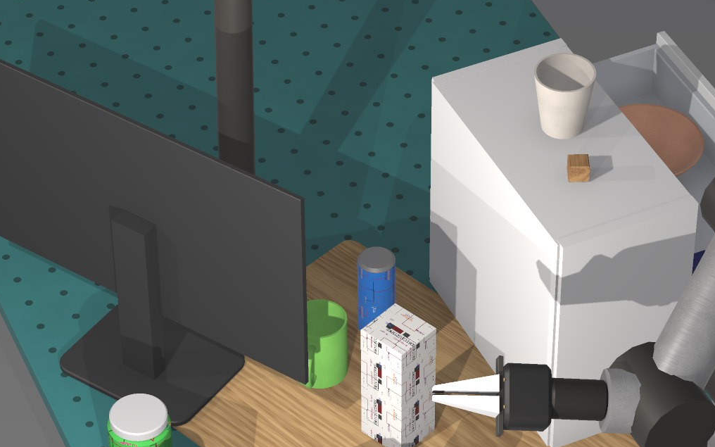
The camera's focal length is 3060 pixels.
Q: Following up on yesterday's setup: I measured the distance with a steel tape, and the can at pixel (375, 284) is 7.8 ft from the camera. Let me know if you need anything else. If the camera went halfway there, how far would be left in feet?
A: 3.9 ft
